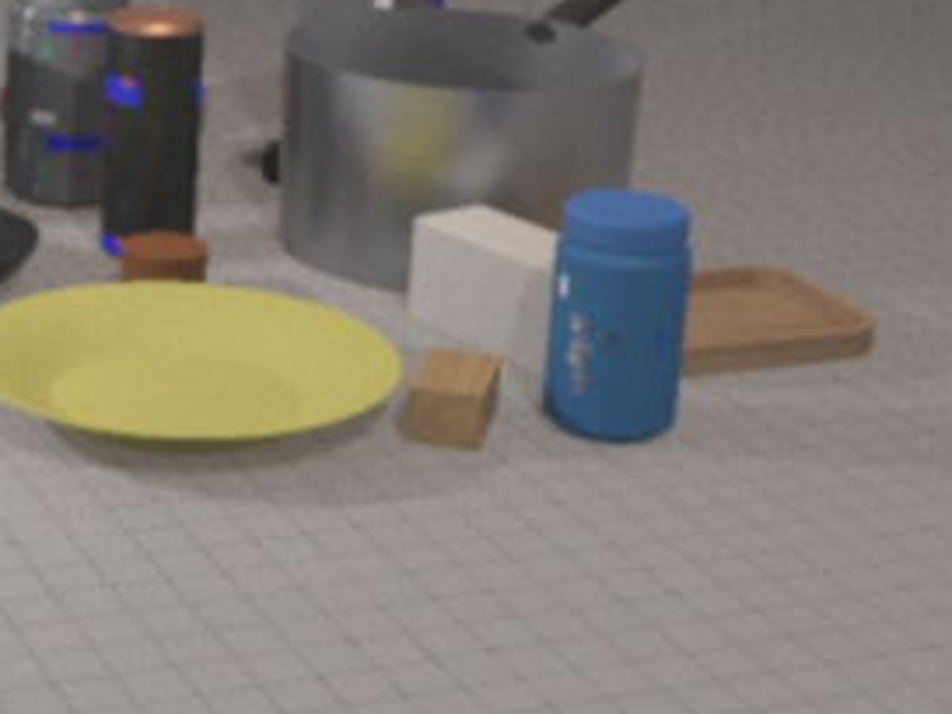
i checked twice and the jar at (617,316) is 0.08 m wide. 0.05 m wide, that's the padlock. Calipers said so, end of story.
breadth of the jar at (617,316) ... 0.08 m
